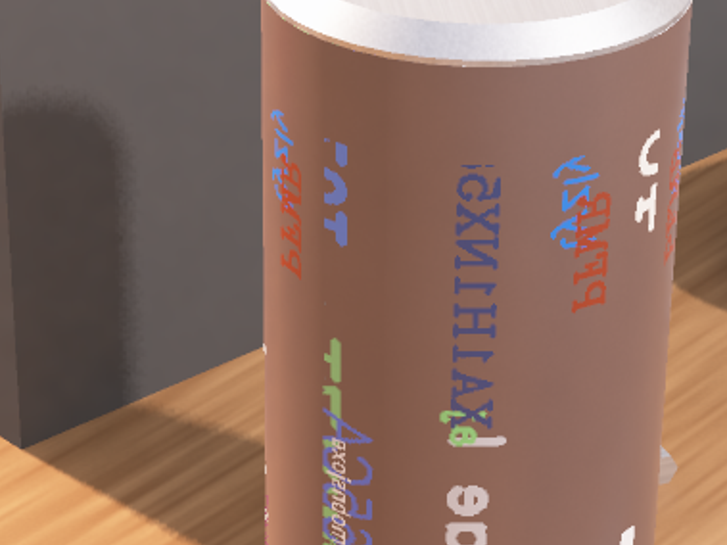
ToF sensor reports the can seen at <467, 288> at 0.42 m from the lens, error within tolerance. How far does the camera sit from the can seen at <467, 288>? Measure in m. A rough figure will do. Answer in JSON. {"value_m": 0.42}
